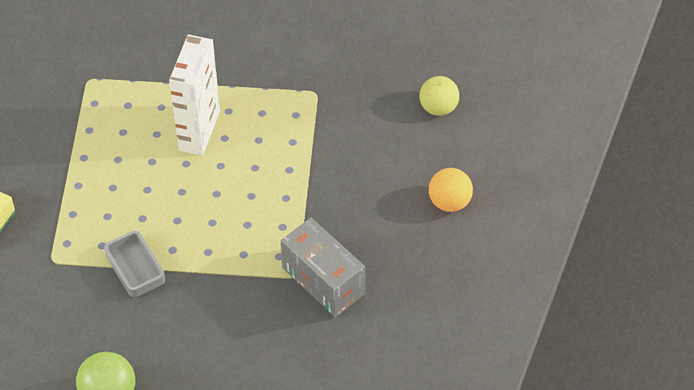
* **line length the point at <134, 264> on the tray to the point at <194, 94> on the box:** 0.27 meters
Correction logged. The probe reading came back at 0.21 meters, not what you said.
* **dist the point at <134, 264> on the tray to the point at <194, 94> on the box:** 0.21 meters
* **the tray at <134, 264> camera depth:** 2.2 meters
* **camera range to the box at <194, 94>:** 2.2 meters
